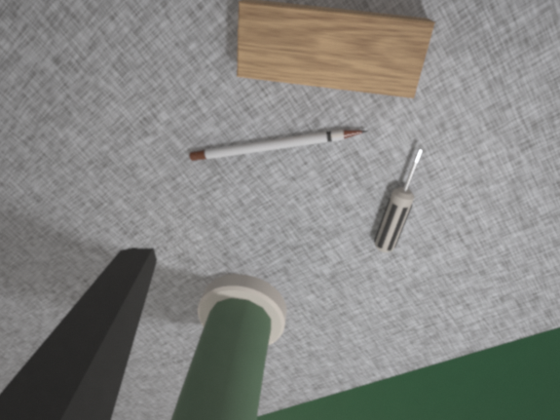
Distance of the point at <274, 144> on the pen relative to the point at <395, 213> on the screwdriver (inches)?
4.3
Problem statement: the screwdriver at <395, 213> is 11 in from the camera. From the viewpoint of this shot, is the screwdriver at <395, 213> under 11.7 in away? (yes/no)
Yes
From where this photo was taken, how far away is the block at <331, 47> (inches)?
8.7
